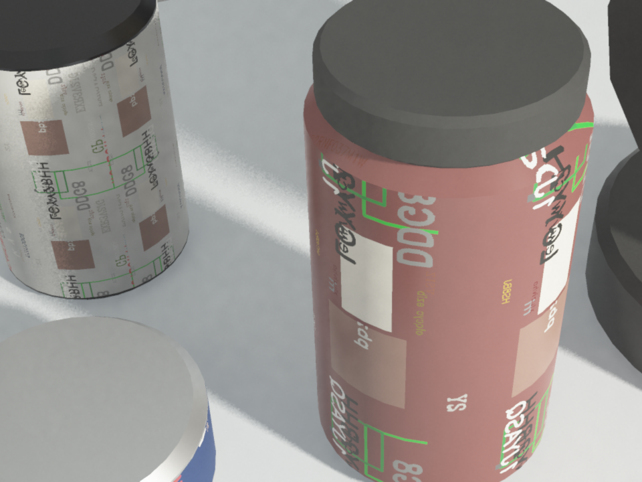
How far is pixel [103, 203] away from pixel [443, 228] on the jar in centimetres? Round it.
16
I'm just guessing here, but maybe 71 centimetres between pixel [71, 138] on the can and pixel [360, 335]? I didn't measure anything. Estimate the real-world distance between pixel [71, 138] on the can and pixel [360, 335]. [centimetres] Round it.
13
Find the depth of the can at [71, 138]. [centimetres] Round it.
37
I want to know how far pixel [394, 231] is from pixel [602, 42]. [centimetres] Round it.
31
